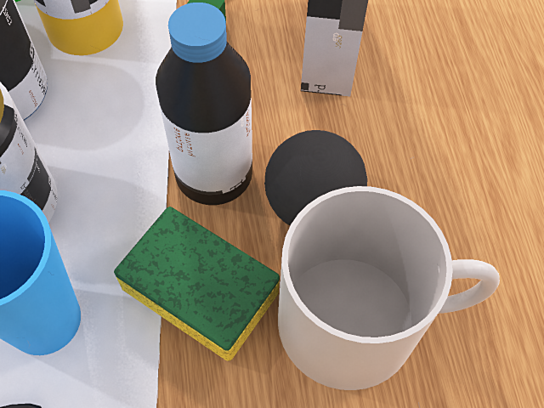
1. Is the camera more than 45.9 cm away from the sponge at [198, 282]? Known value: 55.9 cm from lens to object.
Yep.
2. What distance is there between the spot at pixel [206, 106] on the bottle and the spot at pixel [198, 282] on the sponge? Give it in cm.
Approximately 14.3 cm.
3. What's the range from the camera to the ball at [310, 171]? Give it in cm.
Approximately 55.9 cm.
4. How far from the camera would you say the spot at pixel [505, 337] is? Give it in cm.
Approximately 58.5 cm.
